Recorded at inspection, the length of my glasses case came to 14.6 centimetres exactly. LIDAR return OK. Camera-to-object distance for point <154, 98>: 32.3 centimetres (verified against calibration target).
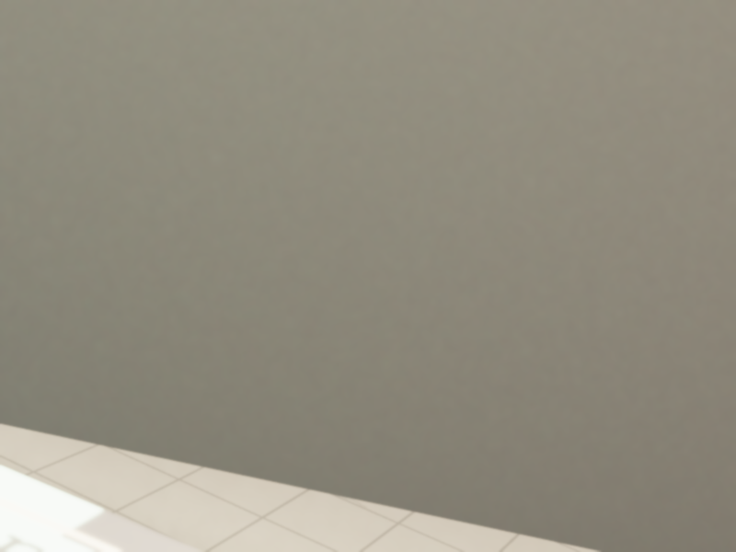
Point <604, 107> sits 31.8 centimetres from the camera.
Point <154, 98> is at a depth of 32.3 centimetres.
